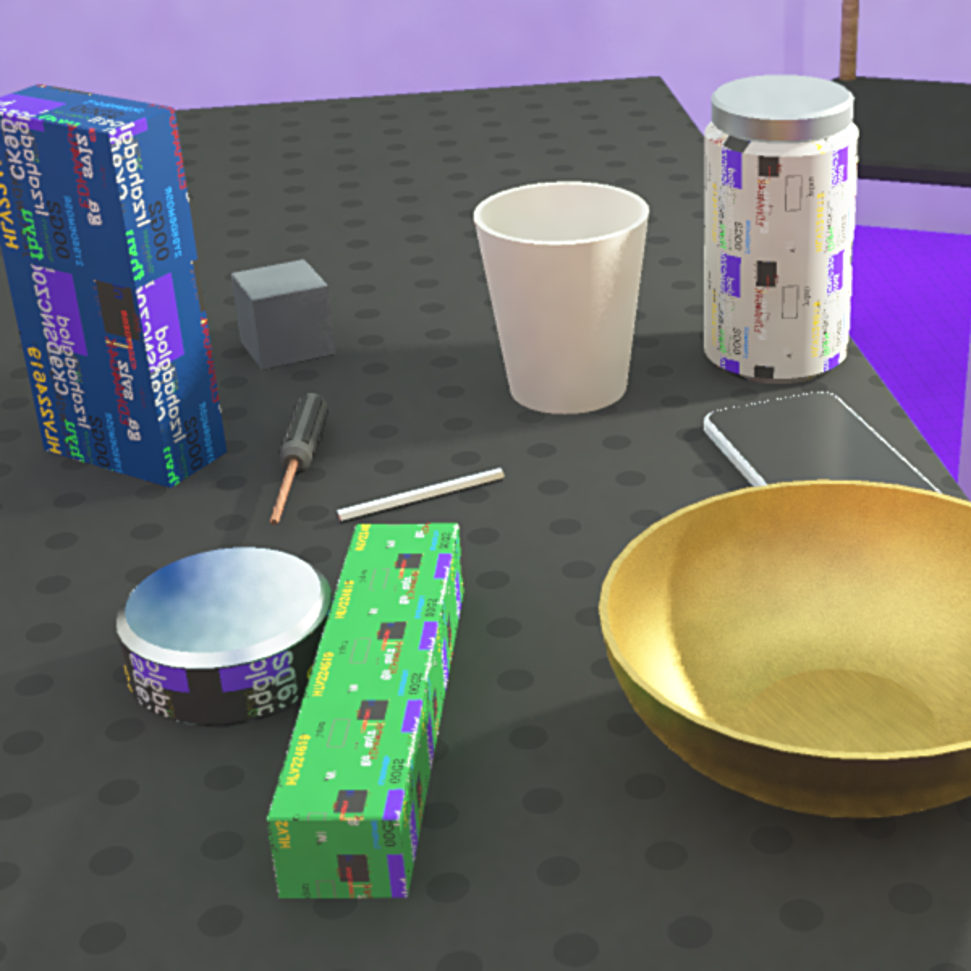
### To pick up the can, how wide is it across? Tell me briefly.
About 7.8 cm.

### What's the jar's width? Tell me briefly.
That'd be about 7.7 cm.

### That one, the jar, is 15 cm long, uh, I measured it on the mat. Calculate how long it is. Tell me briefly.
The answer is 15 cm.

